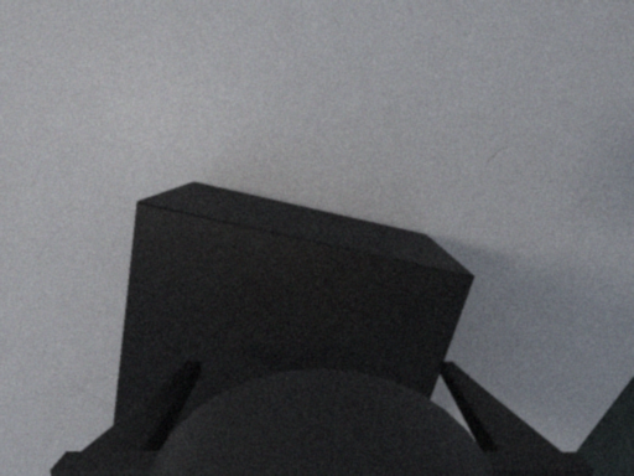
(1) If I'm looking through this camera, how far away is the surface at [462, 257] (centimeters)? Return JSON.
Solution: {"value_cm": 22}
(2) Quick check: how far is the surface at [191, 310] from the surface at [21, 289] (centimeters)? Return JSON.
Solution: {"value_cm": 15}
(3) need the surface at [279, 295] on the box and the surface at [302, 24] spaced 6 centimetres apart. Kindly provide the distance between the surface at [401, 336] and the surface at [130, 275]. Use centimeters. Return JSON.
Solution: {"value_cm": 11}
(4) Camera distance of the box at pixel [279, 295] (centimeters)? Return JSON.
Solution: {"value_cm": 15}
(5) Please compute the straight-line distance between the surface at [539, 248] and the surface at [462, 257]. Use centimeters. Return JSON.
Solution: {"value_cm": 5}
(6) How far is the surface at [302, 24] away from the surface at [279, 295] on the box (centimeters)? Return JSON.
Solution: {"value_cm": 14}
